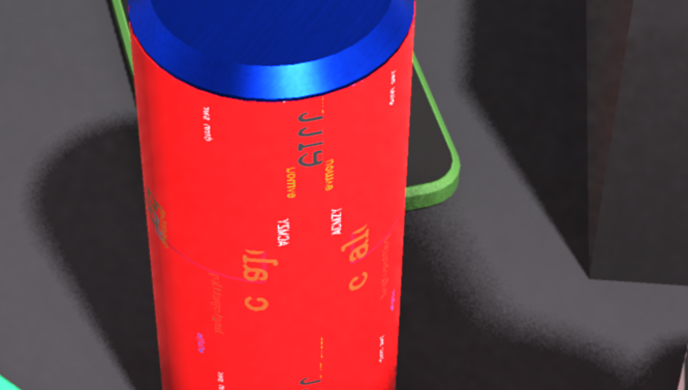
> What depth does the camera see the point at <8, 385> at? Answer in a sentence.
The range from the camera to the point at <8, 385> is 16.2 inches.
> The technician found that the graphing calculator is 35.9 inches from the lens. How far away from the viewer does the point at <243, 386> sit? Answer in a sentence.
The camera is separated from the point at <243, 386> by 15.8 inches.
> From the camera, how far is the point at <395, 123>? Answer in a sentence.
Seen from the camera, the point at <395, 123> lies at a depth of 14.3 inches.
